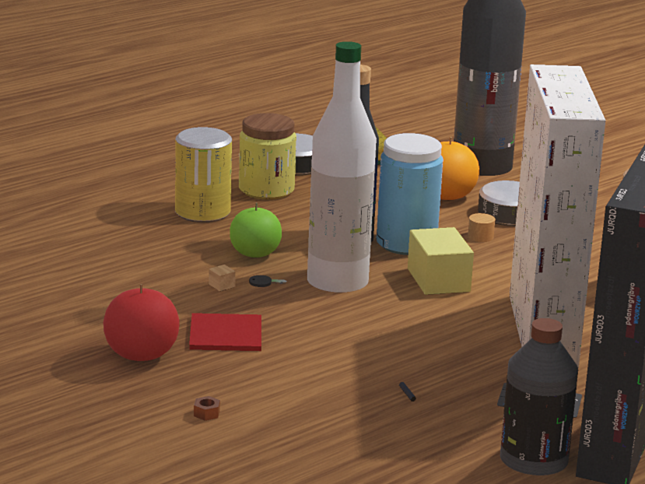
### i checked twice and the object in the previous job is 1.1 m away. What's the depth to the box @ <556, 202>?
1.89 m

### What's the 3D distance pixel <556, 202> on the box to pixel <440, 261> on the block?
0.26 m

